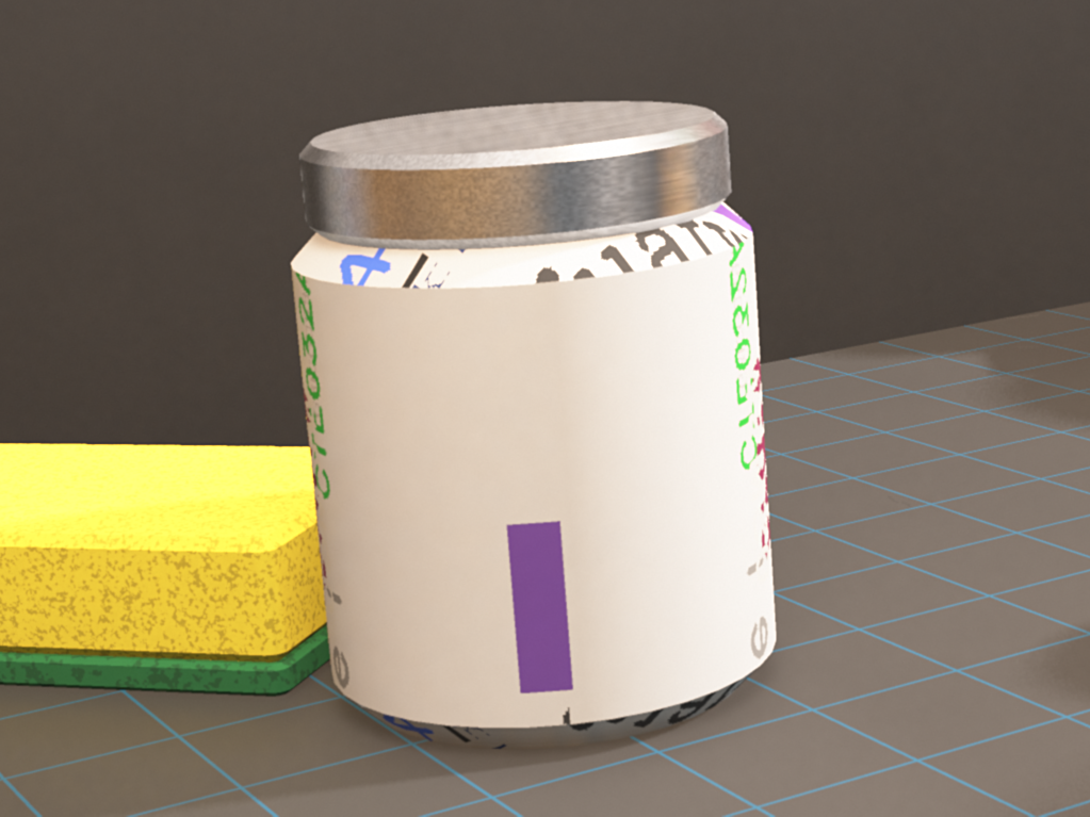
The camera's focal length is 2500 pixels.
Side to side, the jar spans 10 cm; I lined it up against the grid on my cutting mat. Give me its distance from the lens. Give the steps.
Real span ≈ 10.0 cm (as stated)
Opposite edges: (309, 445), (762, 407)
Span in pixels = √((762 − 309)² + (445 − 407)²) = 455 px
Distance from the camera = focal length × real span ÷ span in pixels = 2500 × 10.0 ÷ 455 = 54.9 cm
